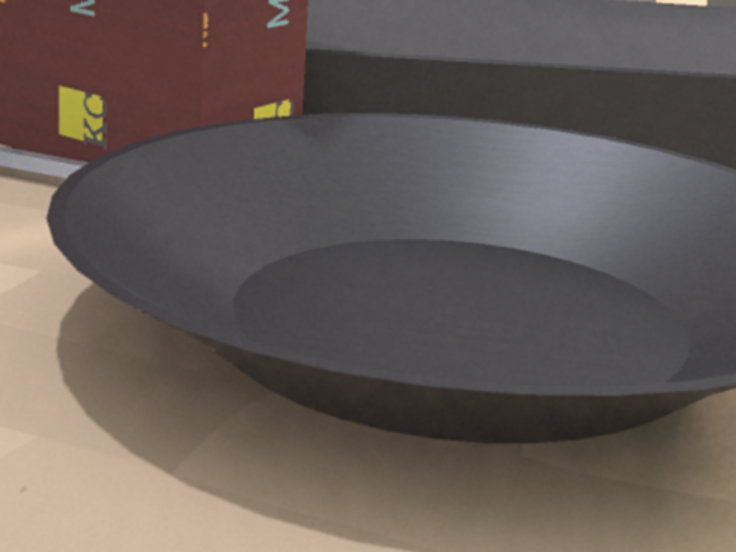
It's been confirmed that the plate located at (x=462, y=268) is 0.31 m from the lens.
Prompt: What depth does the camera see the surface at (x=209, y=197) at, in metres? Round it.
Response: Depth: 0.31 m.

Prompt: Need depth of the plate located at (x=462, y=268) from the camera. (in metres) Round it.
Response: It's 0.31 m away.

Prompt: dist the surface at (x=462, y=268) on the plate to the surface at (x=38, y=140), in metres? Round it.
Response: Straight line: 0.13 m.

